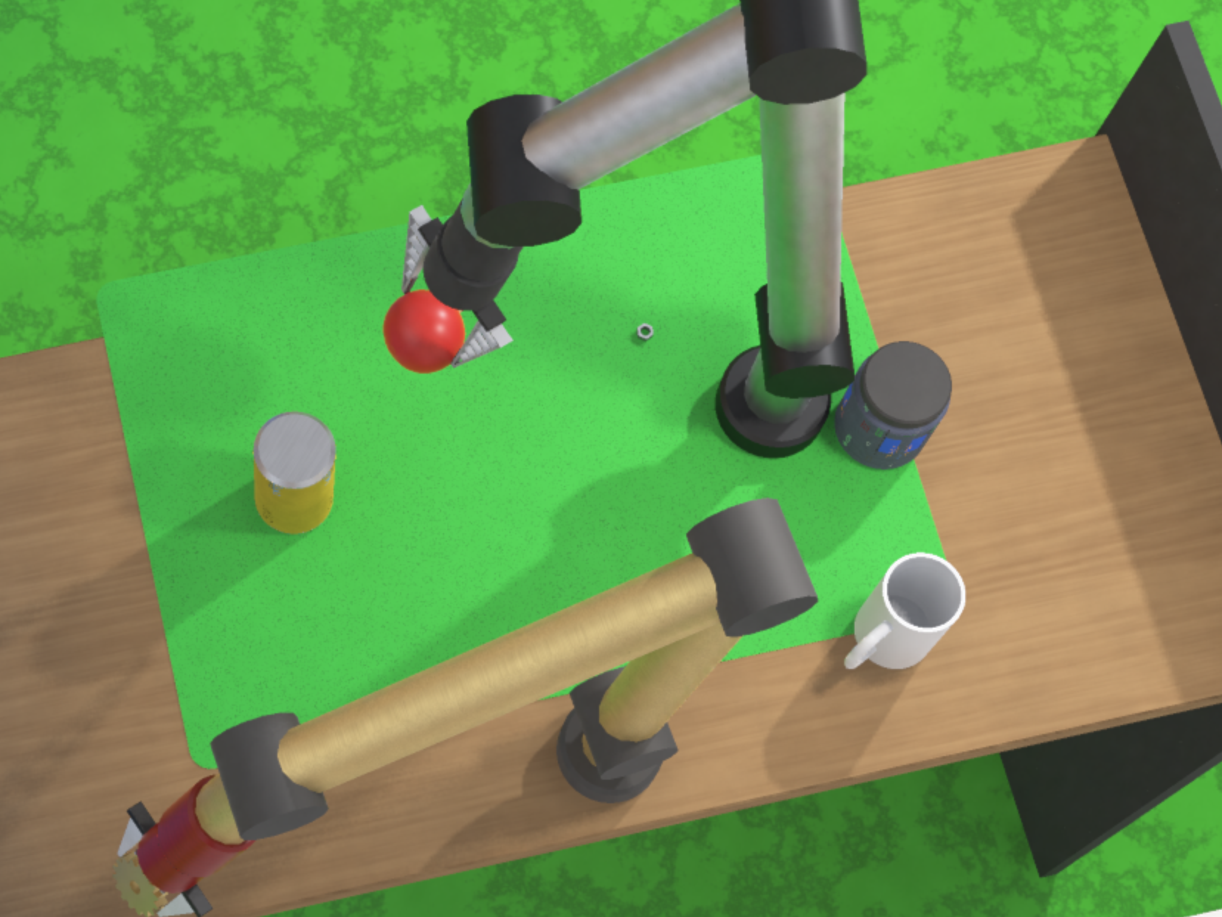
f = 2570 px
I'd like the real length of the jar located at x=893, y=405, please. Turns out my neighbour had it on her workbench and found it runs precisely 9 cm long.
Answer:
9 cm
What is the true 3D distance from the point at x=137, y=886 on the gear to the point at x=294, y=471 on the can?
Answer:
approximately 27 cm
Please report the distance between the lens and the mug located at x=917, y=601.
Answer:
approximately 166 cm
